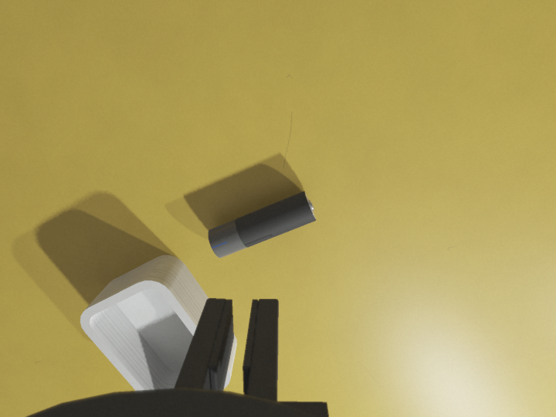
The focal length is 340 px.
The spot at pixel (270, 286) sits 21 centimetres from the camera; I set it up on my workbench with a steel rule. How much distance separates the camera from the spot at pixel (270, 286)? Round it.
That's 21 centimetres.
